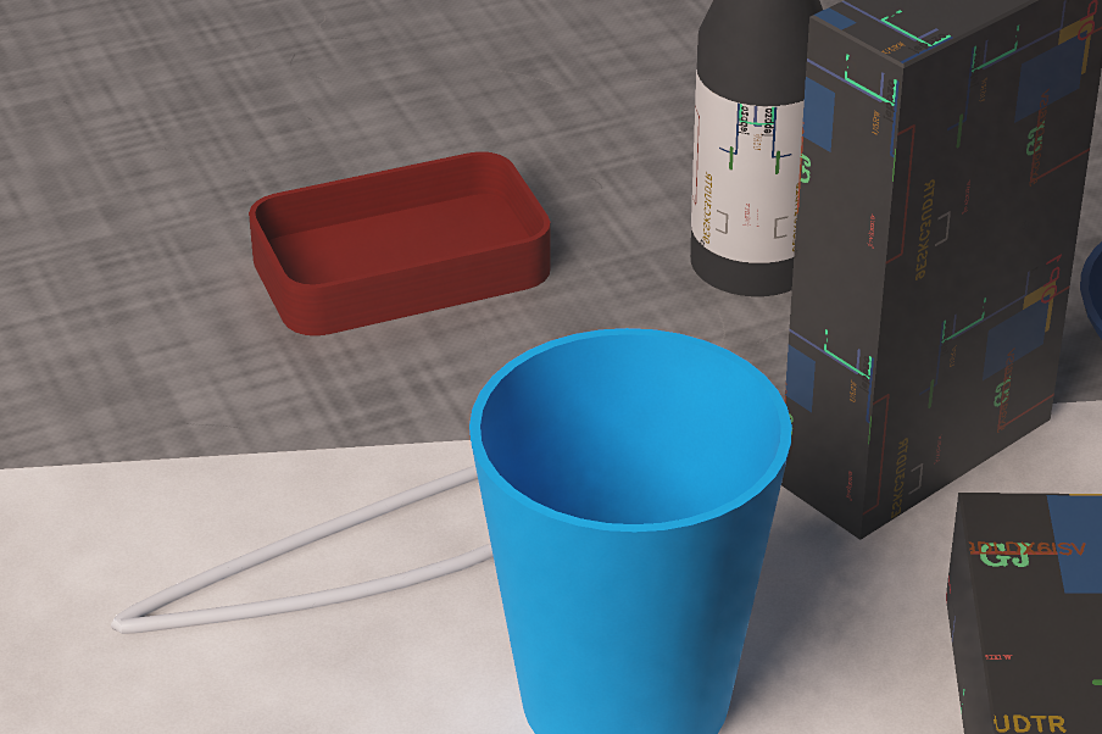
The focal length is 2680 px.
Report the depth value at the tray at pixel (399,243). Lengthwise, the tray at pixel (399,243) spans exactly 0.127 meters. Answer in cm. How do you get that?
True span = 12.7 cm (as stated)
Opposite edges: (258, 273), (546, 212)
Apparent span = √((546 − 258)² + (273 − 212)²) = 294 px
Depth = focal length × true span ÷ apparent span = 2680 × 12.7 ÷ 294 = 115.8 cm
